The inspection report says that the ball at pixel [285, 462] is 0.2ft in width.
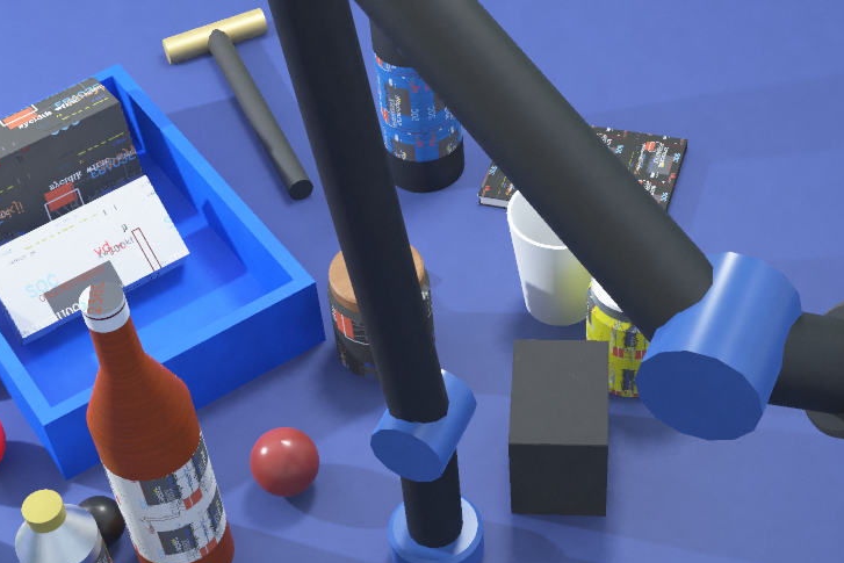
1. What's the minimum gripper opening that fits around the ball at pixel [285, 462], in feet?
0.2ft wide.
